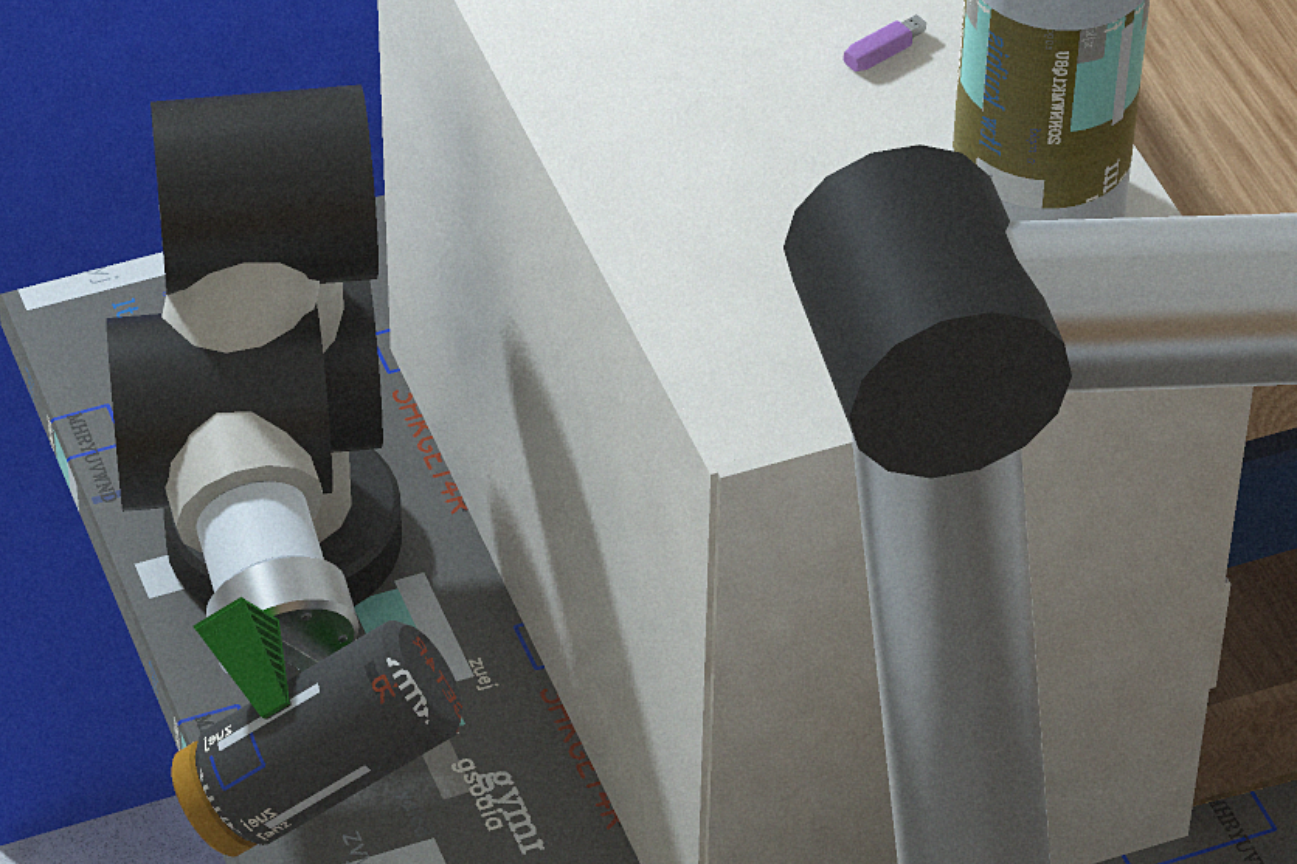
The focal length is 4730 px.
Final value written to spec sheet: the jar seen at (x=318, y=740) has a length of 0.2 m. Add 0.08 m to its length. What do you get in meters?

0.28

